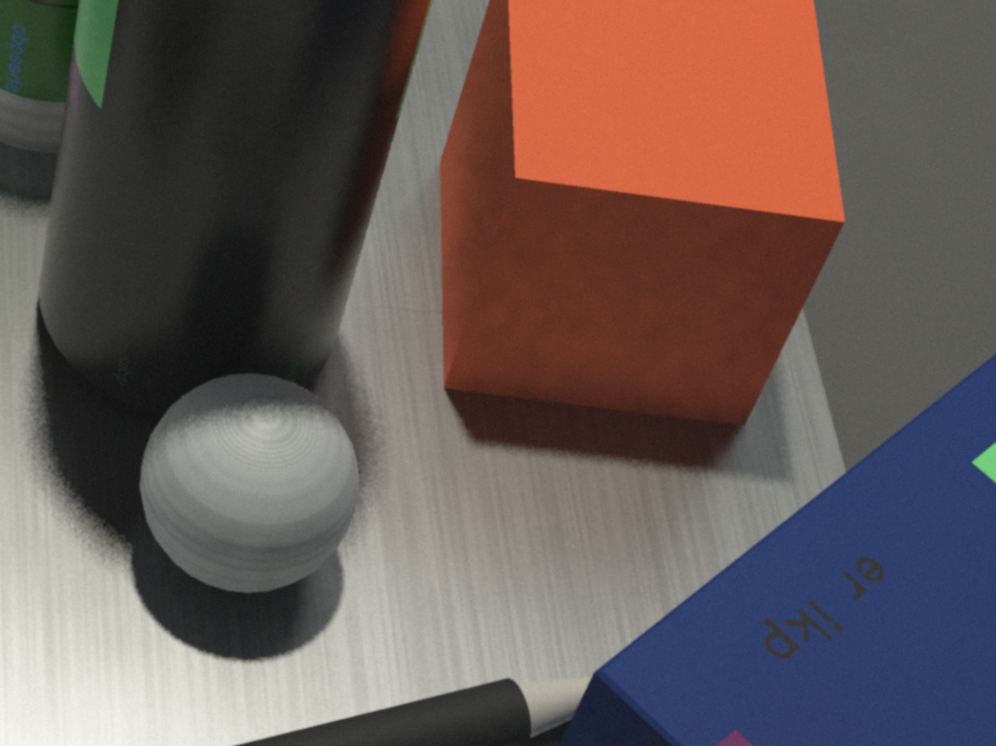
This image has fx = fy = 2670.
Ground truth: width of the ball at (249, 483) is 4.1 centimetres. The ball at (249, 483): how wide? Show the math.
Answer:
True size ≈ 4.1 cm (as stated)
So the width is 4.1 cm.
